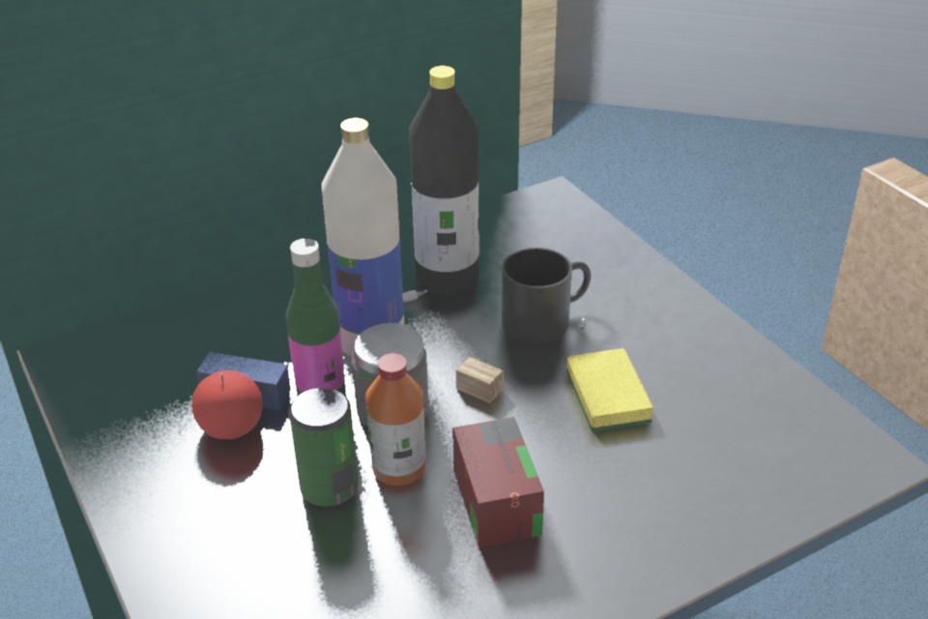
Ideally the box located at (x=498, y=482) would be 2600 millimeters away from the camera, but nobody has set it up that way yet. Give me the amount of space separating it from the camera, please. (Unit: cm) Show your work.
Physical span: about 8.5 cm
Edges: (461, 492), (535, 469)
Span in the image = sqrt((535 - 461)^2 + (492 - 469)^2) = 77 px
Focal length: about 1140 px
Distance from the camera = focal length * physical span / span in the image = 1140 * 8.5 / 77 = 125.8 cm
